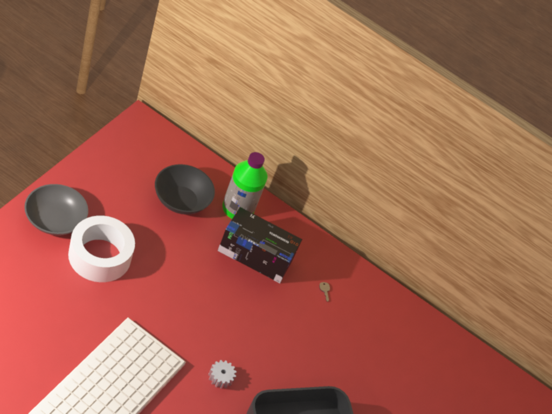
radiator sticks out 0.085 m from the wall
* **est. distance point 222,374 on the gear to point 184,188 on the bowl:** 0.42 m
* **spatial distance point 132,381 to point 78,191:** 0.42 m
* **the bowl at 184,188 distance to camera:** 2.07 m
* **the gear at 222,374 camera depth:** 1.81 m
